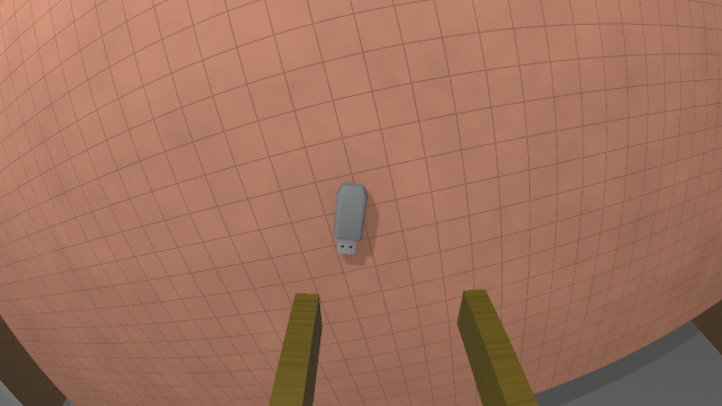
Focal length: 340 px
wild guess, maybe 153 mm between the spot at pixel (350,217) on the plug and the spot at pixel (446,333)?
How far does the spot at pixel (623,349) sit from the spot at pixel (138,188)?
The direct distance between the spot at pixel (138,188) and the spot at pixel (623,349) works out to 505 mm.
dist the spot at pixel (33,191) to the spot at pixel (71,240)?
A straight line from the spot at pixel (33,191) to the spot at pixel (71,240) would be 58 mm long.
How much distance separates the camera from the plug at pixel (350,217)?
The plug at pixel (350,217) is at a depth of 204 mm.
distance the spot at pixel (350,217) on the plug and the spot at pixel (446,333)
Measured in 3D, the distance from the spot at pixel (350,217) on the plug to the spot at pixel (446,333) is 136 mm.
